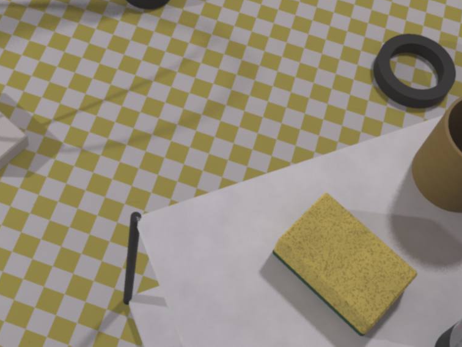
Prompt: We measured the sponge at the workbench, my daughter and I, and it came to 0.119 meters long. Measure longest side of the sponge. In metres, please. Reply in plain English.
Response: 0.119 meters end to end.

